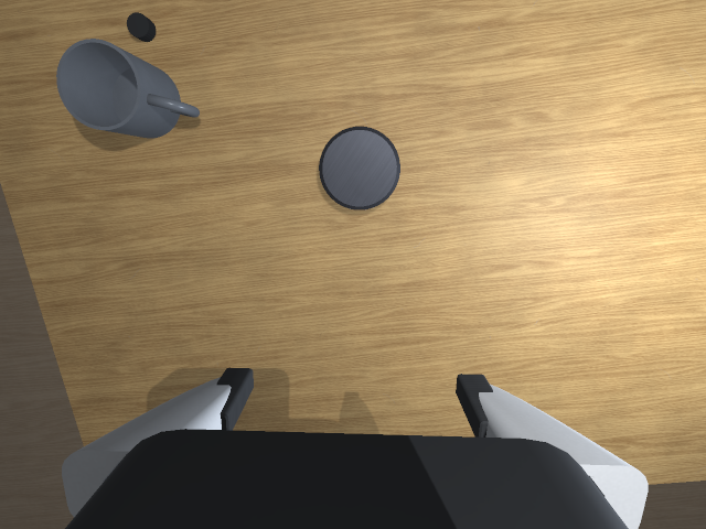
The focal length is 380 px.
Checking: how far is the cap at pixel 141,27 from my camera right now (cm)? Looks like 38.7 cm.
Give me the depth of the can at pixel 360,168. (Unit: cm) 39.3 cm from the camera.
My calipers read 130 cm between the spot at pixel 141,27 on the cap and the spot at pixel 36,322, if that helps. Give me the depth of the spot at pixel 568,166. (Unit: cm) The depth is 41.5 cm.
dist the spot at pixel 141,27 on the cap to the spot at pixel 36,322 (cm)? No need to estimate: it's 130 cm.
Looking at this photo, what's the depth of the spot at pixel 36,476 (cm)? It's 141.3 cm away.
